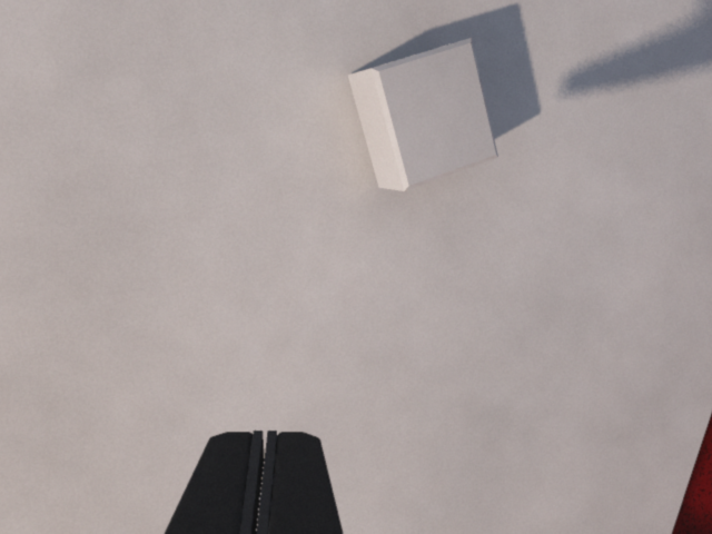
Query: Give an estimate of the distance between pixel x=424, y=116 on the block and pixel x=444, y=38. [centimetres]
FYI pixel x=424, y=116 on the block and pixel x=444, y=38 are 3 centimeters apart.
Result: 3
